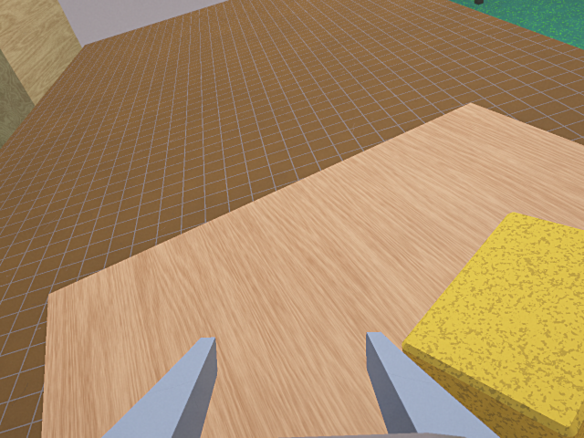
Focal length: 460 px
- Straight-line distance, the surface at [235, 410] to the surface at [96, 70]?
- approximately 77 centimeters
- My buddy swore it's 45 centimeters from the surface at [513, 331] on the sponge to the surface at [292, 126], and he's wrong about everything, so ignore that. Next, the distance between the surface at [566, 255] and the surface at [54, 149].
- approximately 54 centimeters
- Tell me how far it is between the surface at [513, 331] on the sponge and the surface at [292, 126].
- approximately 31 centimeters
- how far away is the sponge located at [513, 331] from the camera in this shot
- approximately 17 centimeters
